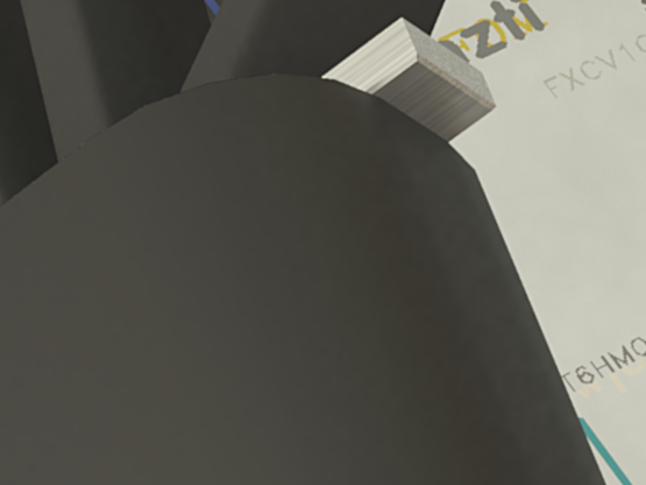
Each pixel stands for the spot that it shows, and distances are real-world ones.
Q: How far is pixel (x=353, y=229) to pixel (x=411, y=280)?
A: ~8 mm
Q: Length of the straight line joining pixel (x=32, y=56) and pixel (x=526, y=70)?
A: ~1084 mm
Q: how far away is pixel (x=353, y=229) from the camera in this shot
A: ~385 mm
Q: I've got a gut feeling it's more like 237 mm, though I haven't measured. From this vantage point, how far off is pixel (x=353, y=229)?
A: ~385 mm
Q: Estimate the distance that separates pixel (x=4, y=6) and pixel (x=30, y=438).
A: ~90 mm
